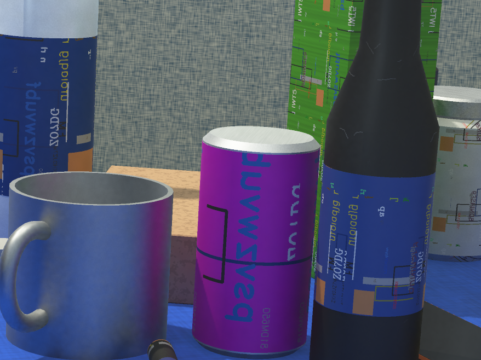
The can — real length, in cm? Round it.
Around 13 centimeters
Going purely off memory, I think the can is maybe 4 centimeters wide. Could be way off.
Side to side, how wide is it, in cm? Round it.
Around 6 centimeters
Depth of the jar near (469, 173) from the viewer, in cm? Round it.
Around 104 centimeters
